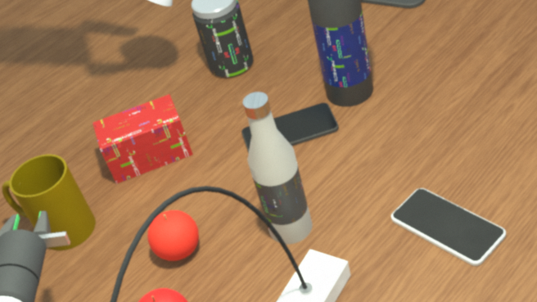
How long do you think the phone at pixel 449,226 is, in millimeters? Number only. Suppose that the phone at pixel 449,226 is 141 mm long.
141

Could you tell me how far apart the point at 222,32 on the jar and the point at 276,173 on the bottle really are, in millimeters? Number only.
401

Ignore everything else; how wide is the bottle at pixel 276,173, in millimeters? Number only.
59

